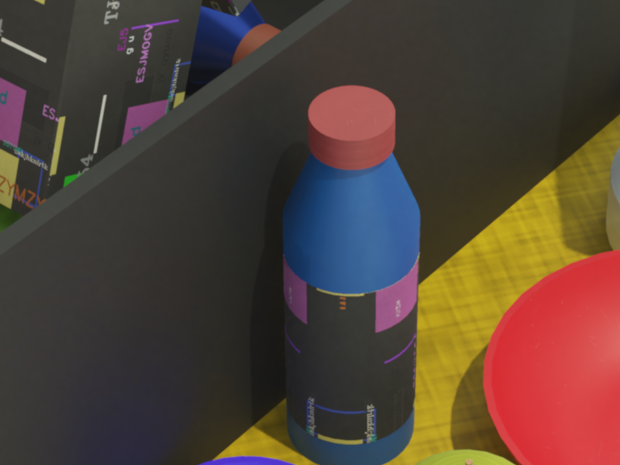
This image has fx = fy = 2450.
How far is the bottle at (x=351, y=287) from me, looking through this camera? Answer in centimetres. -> 86.2 centimetres
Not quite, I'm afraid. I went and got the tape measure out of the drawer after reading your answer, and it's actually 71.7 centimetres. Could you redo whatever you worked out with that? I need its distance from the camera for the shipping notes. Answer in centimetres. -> 71.7 centimetres
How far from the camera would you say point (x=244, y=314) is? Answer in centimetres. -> 75 centimetres
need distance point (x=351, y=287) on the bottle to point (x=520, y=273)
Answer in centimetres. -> 13.5 centimetres
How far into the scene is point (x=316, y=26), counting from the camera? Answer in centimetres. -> 70.9 centimetres
